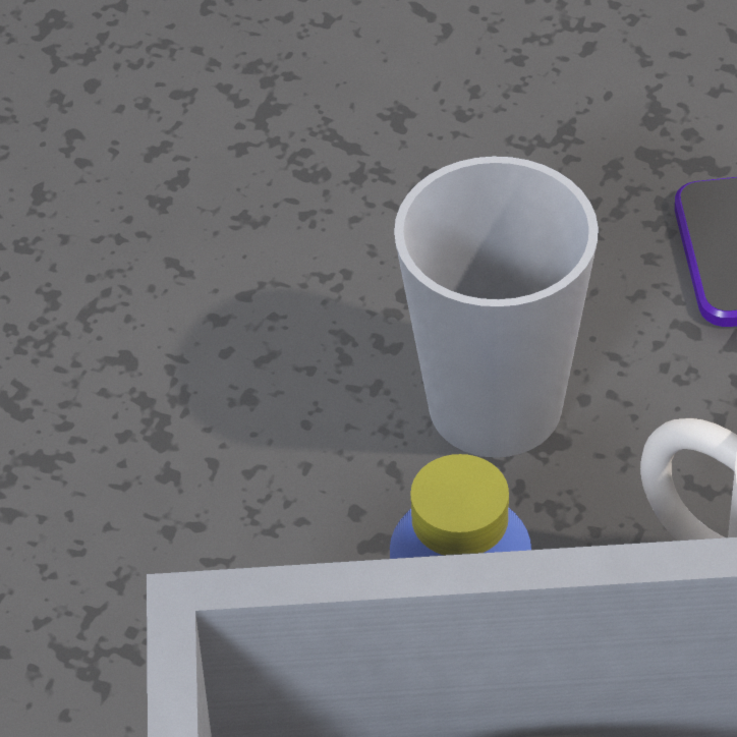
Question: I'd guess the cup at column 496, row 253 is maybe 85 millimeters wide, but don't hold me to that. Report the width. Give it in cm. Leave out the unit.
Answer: 6.1

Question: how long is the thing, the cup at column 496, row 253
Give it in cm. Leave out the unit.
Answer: 10.5

